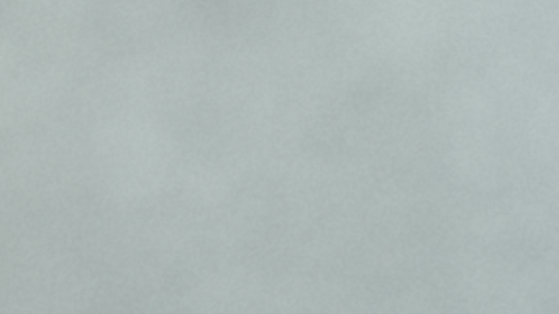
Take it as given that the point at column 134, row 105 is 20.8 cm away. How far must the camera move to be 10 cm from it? It works out to 10.8 cm.
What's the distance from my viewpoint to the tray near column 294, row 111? 20.3 cm.
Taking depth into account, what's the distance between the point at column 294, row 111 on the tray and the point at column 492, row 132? Straight line: 3.9 cm.
